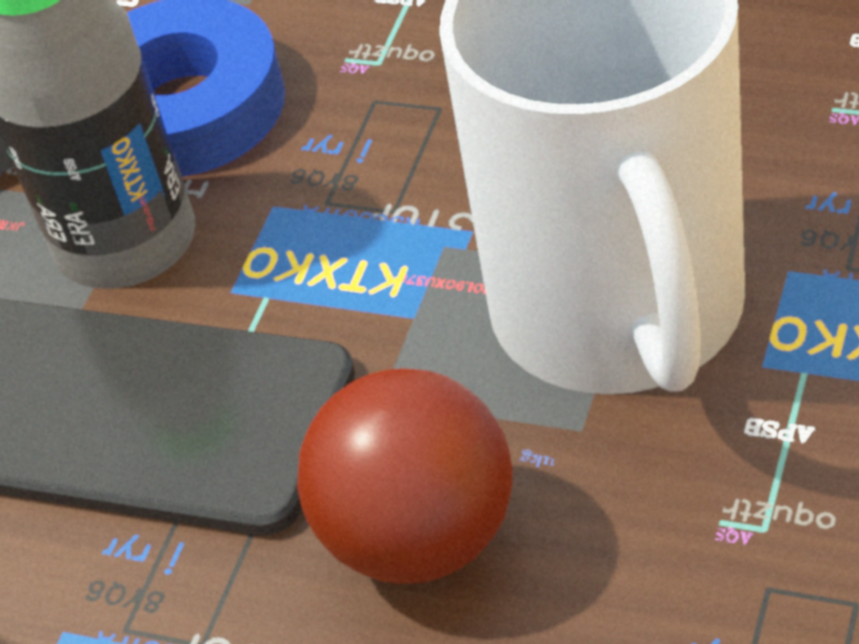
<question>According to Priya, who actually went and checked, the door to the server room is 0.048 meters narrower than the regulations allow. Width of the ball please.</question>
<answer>0.055 meters</answer>
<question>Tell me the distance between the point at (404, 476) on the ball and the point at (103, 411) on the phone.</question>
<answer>0.125 meters</answer>
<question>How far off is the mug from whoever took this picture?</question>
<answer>0.496 meters</answer>
